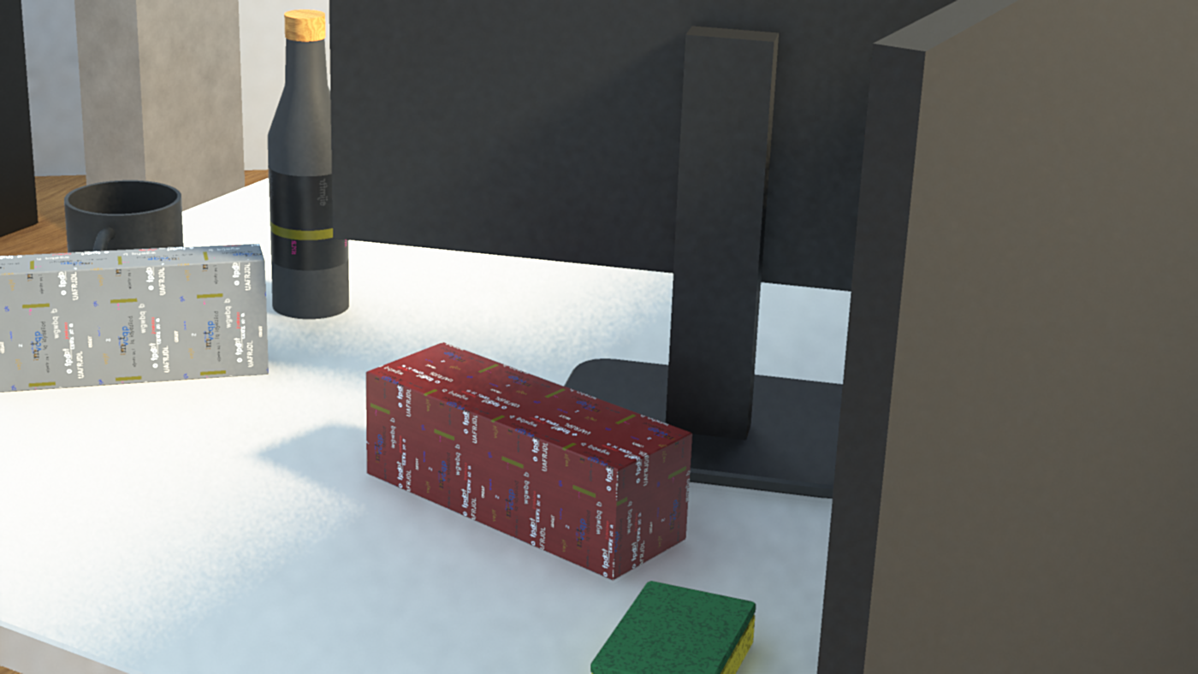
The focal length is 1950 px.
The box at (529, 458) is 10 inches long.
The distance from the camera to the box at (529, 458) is 53 inches.
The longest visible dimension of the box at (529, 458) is 10 inches.
